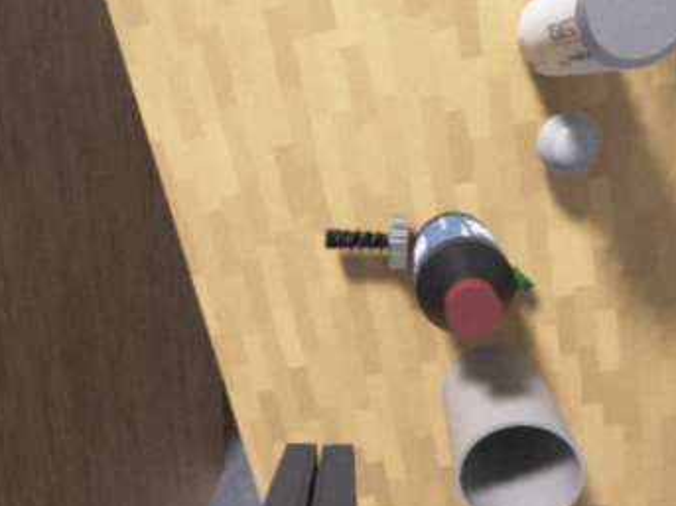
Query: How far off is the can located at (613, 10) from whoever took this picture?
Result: About 25 centimeters.
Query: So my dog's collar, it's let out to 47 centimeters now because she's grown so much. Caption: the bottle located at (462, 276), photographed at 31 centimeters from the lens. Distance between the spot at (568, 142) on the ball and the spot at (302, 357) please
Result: About 25 centimeters.
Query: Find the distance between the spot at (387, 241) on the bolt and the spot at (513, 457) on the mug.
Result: About 19 centimeters.
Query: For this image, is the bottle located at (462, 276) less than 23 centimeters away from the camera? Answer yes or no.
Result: No.
